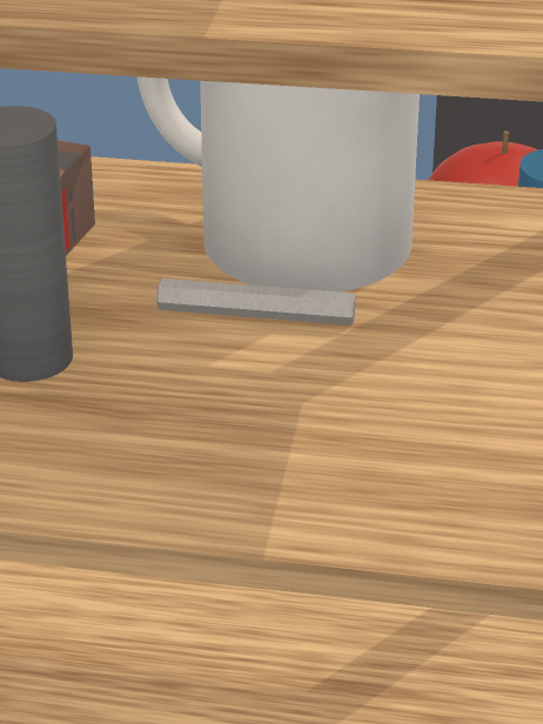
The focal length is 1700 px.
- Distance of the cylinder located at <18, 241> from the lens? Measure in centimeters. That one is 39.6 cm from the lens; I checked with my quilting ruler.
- 39.6 cm
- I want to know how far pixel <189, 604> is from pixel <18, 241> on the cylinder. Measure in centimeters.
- 16.9 cm
